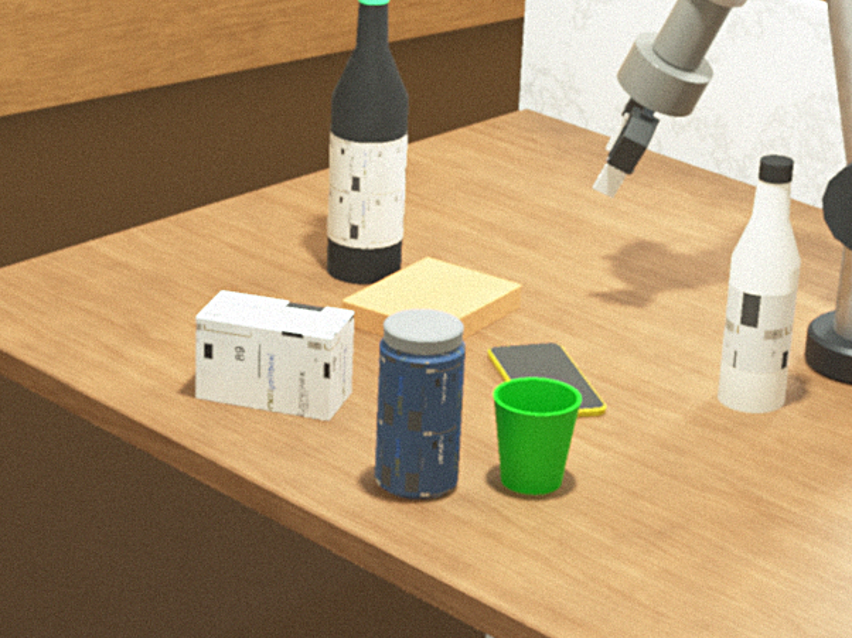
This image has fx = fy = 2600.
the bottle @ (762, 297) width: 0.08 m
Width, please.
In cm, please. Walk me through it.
Actual size = 8.0 cm (given)
Answer: 8.0 cm
